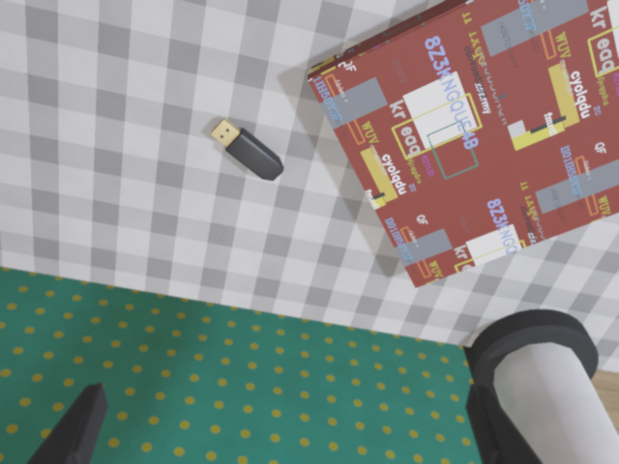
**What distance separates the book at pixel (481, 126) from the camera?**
31.9 cm

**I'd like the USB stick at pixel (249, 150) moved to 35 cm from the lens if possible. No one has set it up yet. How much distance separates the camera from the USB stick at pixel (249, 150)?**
33.7 cm

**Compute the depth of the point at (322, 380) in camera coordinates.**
80.6 cm

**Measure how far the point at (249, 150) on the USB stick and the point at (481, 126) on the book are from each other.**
13 cm

